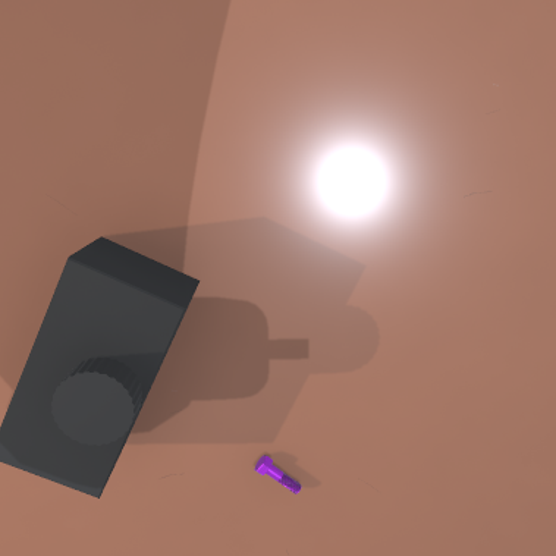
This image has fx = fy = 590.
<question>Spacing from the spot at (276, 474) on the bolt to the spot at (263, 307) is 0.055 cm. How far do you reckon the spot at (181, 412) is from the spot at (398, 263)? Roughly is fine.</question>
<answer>14 cm</answer>
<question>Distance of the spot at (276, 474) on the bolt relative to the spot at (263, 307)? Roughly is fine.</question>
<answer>0.055 cm can't be right. It looks like about 9 cm.</answer>
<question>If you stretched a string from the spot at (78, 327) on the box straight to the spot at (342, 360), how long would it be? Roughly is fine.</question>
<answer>13 cm</answer>
